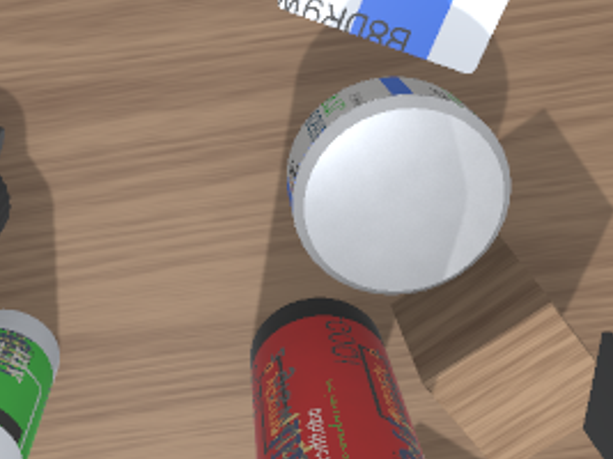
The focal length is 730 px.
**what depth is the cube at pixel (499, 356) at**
It's roughly 0.292 m from the lens.

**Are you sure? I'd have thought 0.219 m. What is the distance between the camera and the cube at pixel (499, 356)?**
0.292 m or so.

